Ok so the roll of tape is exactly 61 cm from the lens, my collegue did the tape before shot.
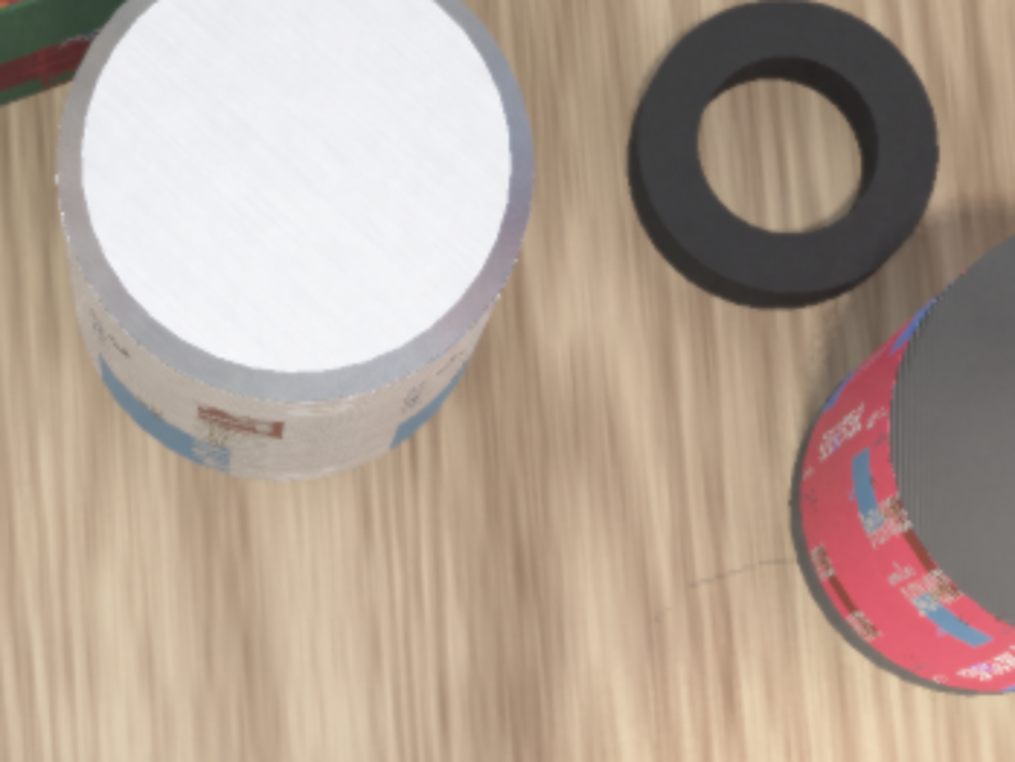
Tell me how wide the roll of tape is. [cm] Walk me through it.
Depth ≈ 61.0 cm (given)
Edges: (670, 263), (892, 41)
Size in the image = √((892 − 670)² + (263 − 41)²) = 314 px
Focal length ≈ 4030 px
Physical size = depth × size in the image ÷ focal length = 61.0 × 314 ÷ 4030 = 4.8 cm
